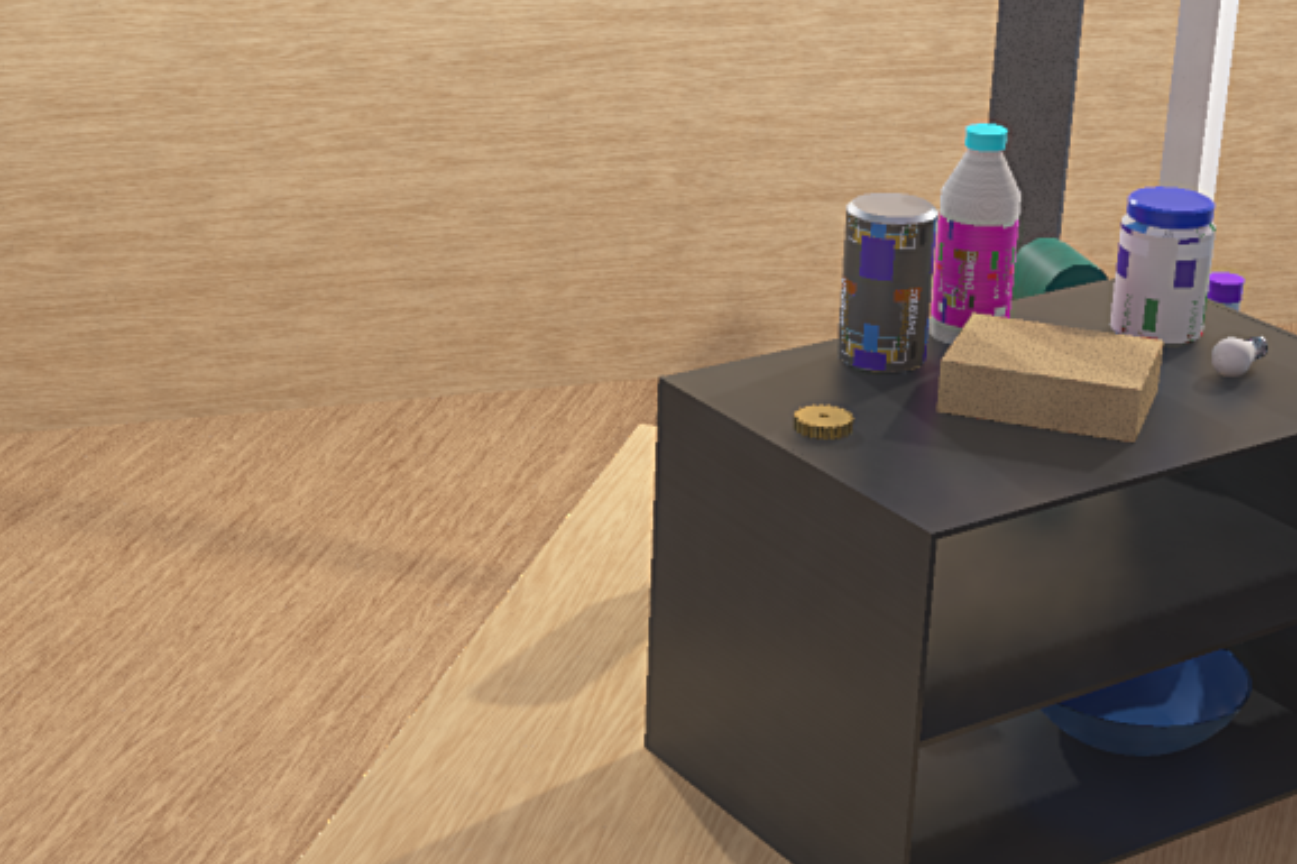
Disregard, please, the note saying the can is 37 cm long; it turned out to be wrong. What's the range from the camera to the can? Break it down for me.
Real size ≈ 13.3 cm
Edges: (879, 374), (893, 193)
Size in the image = √((893 − 879)² + (374 − 193)²) = 182 px
Focal length ≈ 2470 px
Distance from the camera = focal length × real size ÷ size in the image = 2470 × 13.3 ÷ 182 = 180.5 cm
